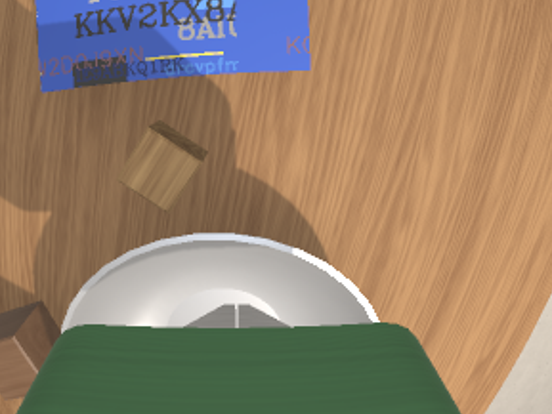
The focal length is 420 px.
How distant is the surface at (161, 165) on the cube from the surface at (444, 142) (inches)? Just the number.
6
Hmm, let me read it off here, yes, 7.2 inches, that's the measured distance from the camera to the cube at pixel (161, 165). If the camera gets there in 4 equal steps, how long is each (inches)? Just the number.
1.8
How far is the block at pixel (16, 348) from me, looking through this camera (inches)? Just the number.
7.6
